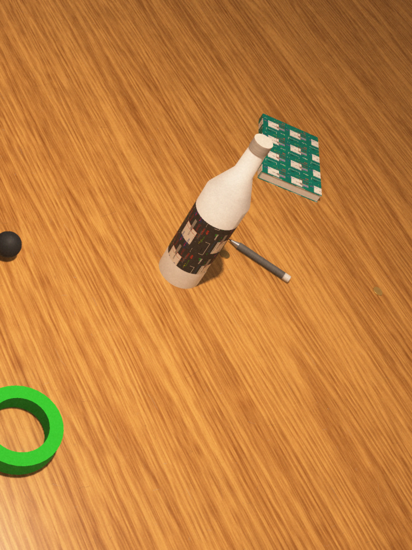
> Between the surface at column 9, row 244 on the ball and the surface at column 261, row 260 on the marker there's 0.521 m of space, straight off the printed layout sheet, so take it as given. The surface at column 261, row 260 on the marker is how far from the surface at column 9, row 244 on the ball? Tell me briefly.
0.521 m
